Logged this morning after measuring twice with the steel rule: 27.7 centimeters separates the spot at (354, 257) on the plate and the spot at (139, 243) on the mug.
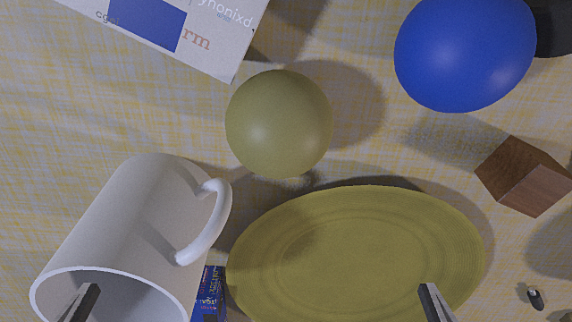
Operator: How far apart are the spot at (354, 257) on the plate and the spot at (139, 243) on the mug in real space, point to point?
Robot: Straight line: 27.7 centimeters.
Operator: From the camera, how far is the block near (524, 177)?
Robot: 29.8 centimeters from the camera.
